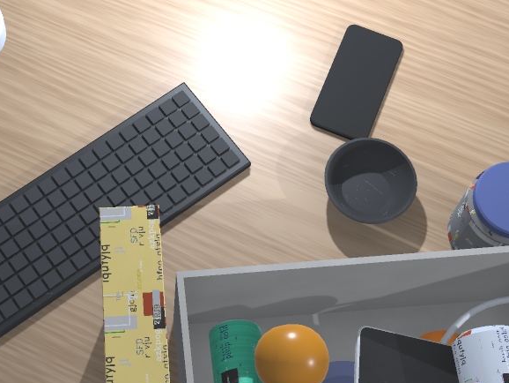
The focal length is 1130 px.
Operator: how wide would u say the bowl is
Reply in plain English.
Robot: The span of the bowl from edge to edge is 102 mm.
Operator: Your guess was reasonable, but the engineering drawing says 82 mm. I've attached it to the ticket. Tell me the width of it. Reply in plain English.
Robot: Width-wise, the bowl comes in at 82 mm.
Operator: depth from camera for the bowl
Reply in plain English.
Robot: Relative to the camera, the bowl sits at a depth of 1047 mm.
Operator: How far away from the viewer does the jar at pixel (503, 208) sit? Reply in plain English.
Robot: The distance from the camera to the jar at pixel (503, 208) is 936 mm.
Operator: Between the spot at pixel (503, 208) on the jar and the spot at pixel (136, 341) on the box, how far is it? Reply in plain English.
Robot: The Euclidean distance from the spot at pixel (136, 341) on the box to the spot at pixel (503, 208) on the jar measures 366 mm.
